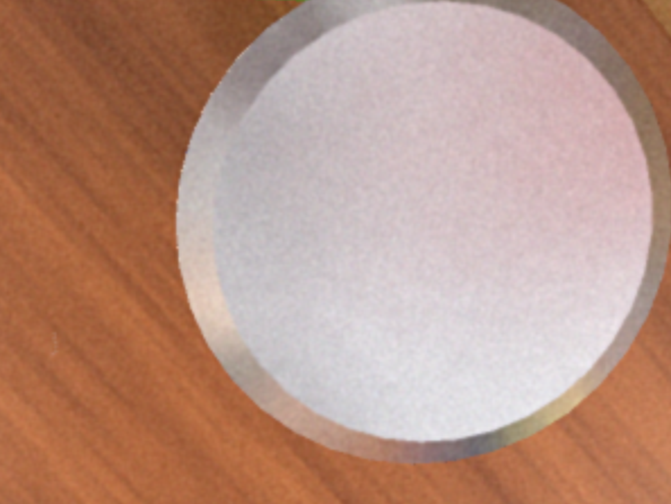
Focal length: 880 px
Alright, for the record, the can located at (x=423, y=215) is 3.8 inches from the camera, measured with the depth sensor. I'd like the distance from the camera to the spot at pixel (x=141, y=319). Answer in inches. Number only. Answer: 9.3
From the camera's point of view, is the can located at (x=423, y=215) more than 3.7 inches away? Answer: Yes.
